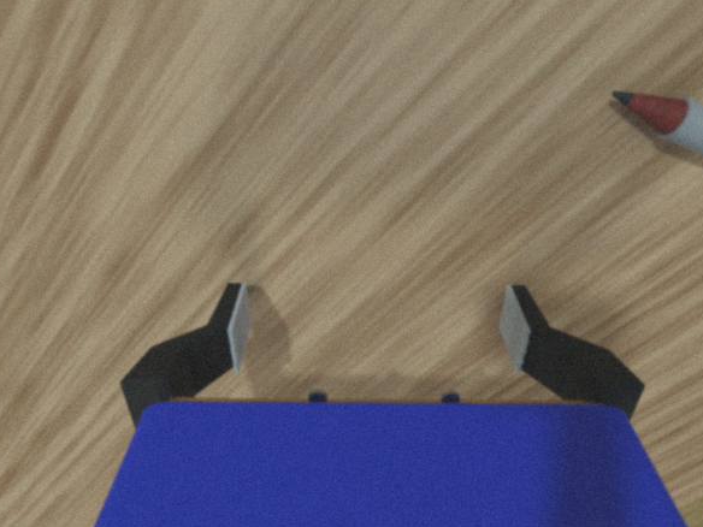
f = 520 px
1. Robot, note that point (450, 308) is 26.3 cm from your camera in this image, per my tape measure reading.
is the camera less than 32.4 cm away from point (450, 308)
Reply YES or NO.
YES
